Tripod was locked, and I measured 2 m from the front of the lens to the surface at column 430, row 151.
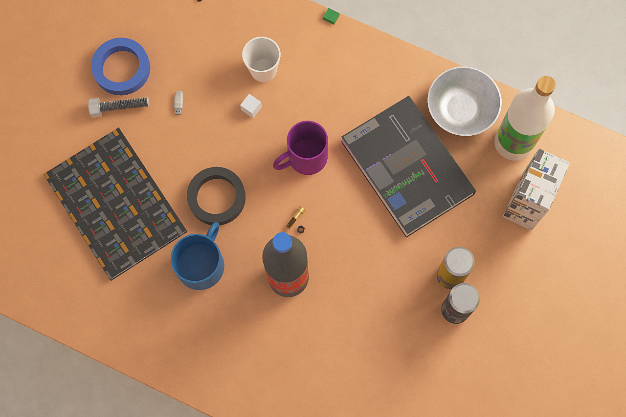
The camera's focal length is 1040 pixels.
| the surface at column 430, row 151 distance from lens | 2 m |
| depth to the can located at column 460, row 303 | 1.82 m |
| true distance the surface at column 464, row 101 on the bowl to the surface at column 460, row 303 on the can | 0.45 m |
